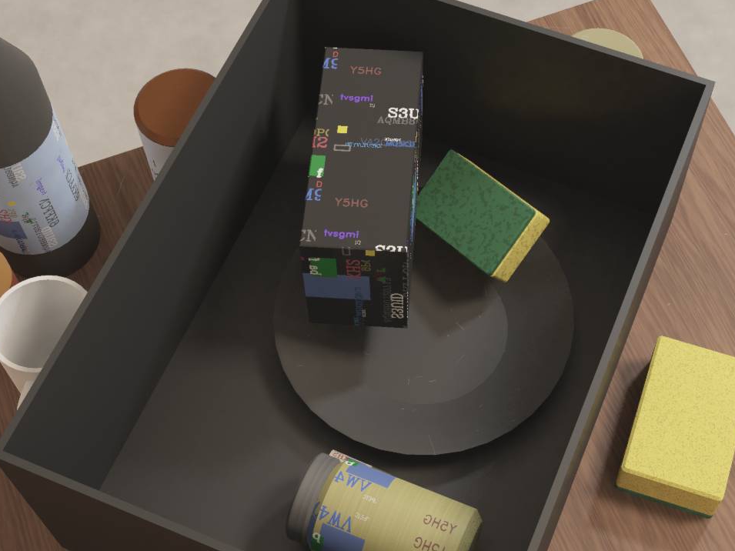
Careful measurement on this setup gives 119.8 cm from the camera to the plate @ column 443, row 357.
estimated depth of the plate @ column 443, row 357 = 119.8 cm
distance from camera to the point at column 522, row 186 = 128.6 cm
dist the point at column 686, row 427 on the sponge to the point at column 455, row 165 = 30.5 cm
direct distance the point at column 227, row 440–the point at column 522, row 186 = 37.1 cm
